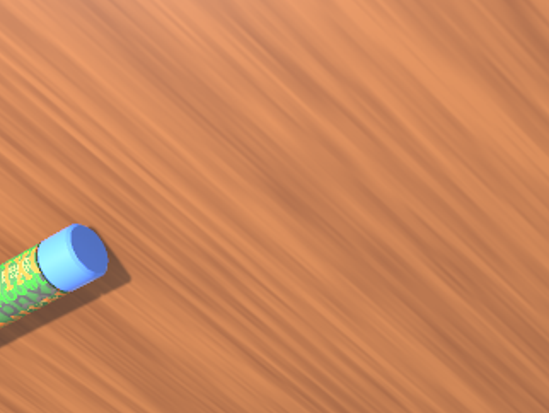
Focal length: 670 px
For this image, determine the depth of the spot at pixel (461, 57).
18.6 cm
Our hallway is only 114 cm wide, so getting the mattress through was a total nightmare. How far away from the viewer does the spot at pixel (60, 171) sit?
21.7 cm
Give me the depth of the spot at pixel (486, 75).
18.7 cm
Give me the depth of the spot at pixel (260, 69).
19.6 cm
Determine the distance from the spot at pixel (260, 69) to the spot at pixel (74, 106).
5.8 cm
